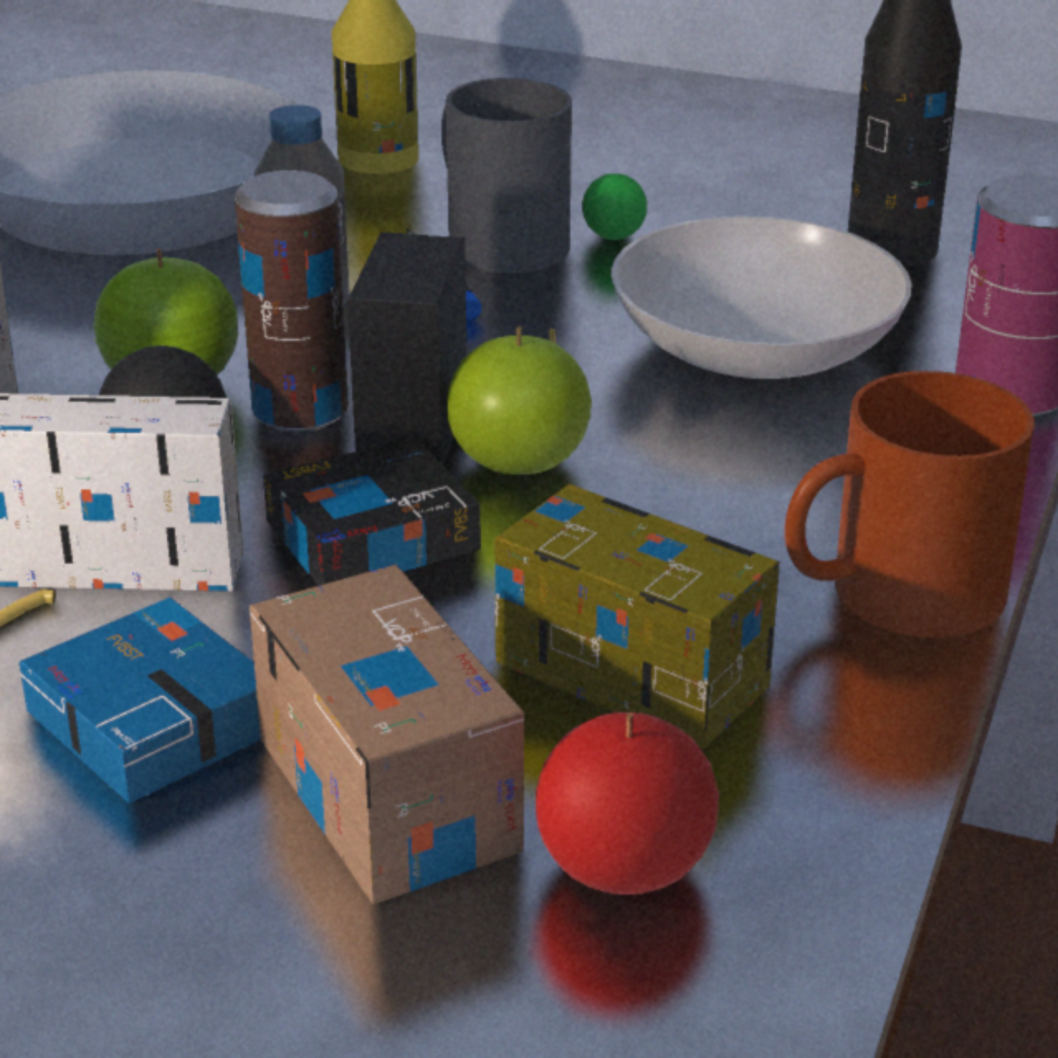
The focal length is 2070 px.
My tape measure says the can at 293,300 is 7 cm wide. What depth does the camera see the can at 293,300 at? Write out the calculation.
Actual span ≈ 7.0 cm (given)
Opposite edges: (243, 304), (342, 299)
Span in the image = sqrt((342 - 243)^2 + (304 - 299)^2) = 99 px
Distance = focal length * actual span / span in the image = 2070 * 7.0 / 99 = 146.4 cm
